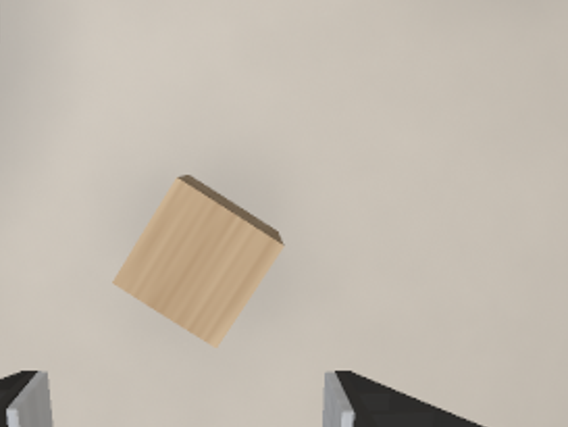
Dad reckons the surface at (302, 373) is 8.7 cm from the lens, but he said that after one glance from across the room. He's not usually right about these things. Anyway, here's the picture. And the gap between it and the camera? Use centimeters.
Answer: 23.1
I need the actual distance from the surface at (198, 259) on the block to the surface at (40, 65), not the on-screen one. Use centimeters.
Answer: 9.9
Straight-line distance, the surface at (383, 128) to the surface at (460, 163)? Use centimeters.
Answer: 3.2
